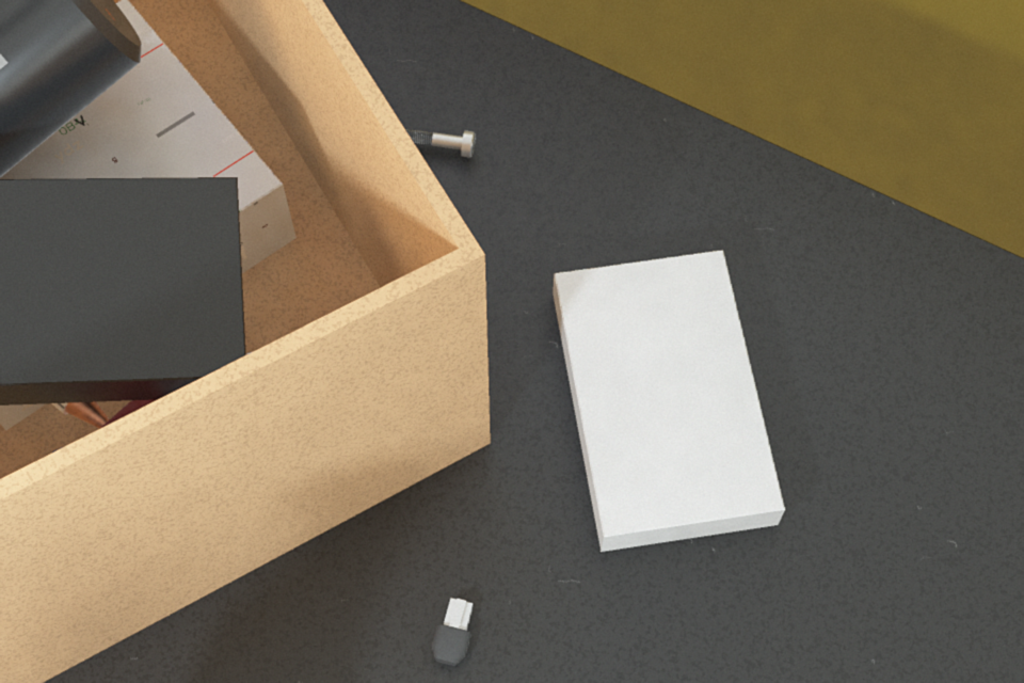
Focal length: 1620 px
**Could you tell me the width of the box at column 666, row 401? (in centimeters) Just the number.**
9.7

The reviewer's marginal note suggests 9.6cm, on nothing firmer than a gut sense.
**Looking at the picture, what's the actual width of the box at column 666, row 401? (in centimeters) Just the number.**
9.7

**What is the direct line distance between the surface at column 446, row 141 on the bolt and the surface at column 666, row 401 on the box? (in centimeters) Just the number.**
21

